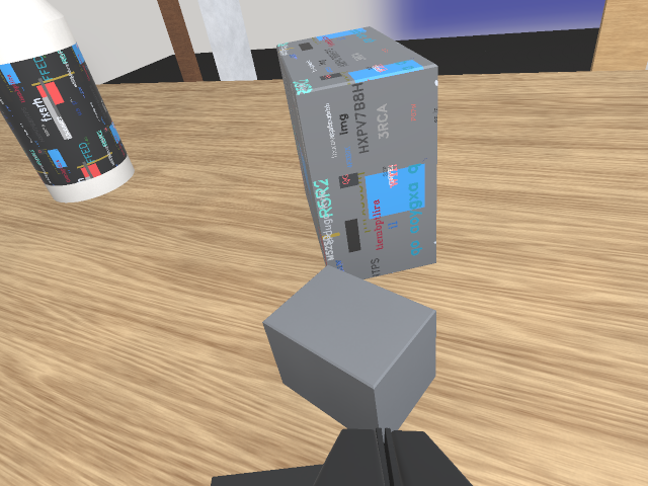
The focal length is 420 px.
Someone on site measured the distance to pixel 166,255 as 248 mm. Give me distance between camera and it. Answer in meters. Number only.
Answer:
0.248
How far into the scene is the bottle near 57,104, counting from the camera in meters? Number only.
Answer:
0.289
